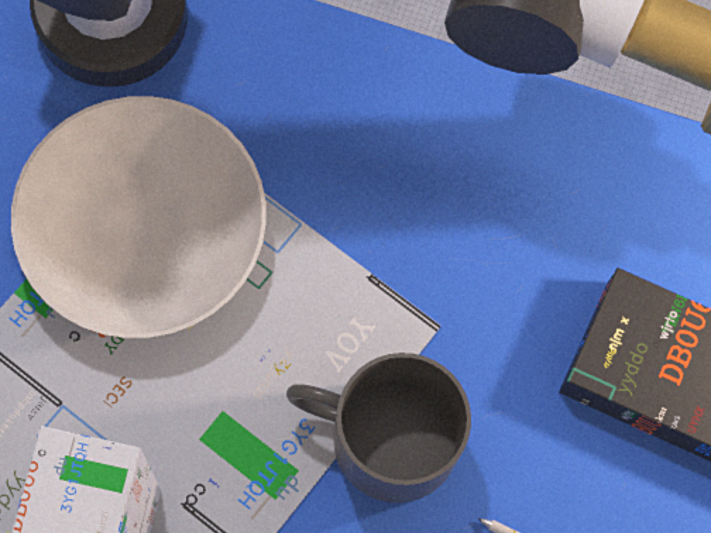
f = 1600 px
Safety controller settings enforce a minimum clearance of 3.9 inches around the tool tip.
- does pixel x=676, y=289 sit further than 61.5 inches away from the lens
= no
